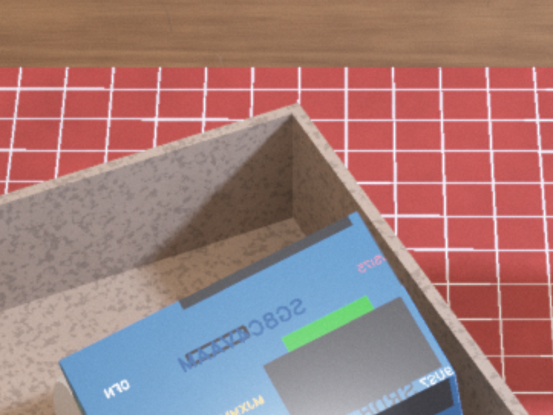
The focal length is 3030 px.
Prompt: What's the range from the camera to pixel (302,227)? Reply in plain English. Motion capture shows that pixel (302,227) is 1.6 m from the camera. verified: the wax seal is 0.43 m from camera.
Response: The range from the camera to pixel (302,227) is 1.6 m.

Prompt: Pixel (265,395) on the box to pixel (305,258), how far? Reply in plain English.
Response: From pixel (265,395) on the box to pixel (305,258) it is 0.07 m.

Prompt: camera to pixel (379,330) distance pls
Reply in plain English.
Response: Pixel (379,330) has a depth from the camera of 1.35 m.

